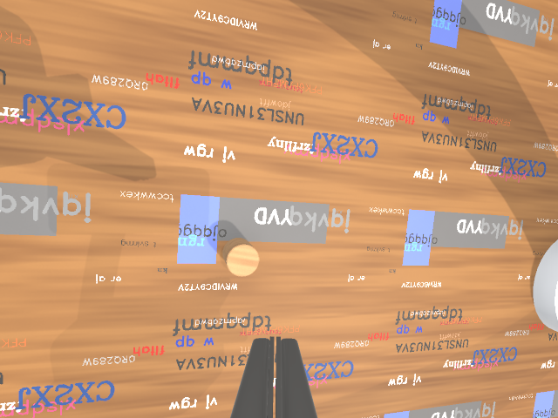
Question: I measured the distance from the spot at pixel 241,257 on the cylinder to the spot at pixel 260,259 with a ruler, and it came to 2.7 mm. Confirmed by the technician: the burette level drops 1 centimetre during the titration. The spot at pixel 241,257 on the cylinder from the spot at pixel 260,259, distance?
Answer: It looks closer to 2.7 centimetres, so I'd double-check that 2.7 mm.

